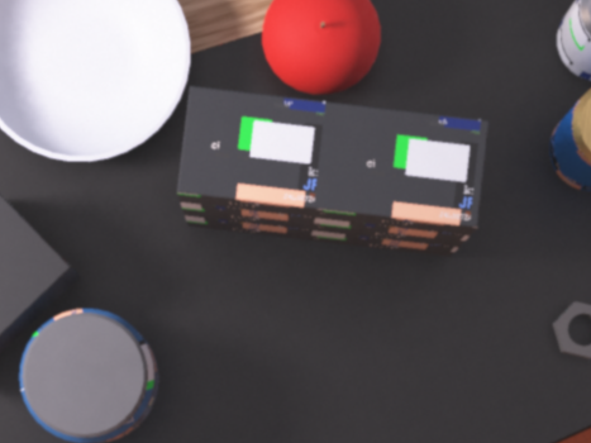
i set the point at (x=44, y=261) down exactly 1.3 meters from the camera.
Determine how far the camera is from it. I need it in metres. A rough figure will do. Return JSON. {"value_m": 1.3}
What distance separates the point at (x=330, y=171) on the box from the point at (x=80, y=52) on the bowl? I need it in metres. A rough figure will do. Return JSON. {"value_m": 0.2}
